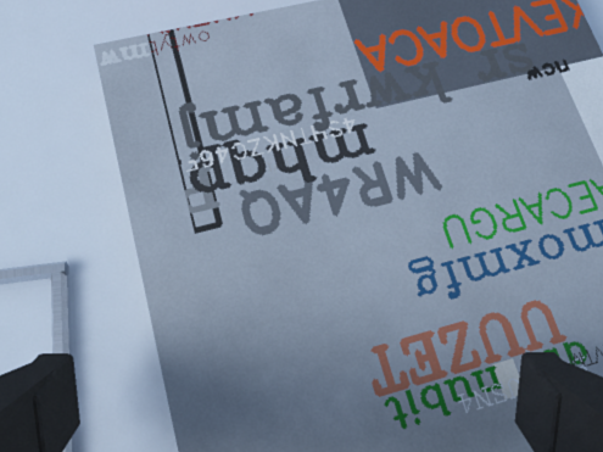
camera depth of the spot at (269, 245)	16 centimetres
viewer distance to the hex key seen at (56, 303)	16 centimetres
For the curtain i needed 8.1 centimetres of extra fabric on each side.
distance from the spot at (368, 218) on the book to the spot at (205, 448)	8 centimetres
